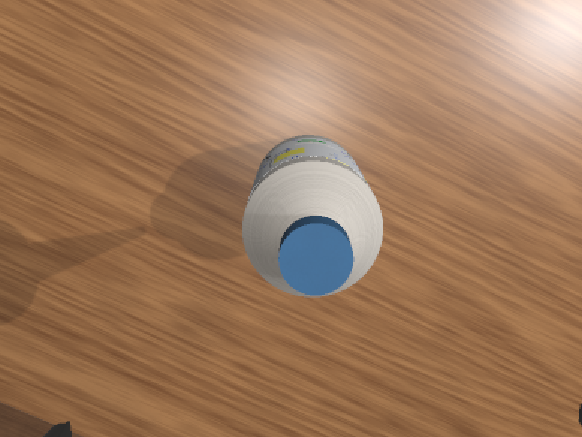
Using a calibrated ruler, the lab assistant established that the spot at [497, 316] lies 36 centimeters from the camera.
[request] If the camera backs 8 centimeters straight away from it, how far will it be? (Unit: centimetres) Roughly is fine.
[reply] 44 centimeters
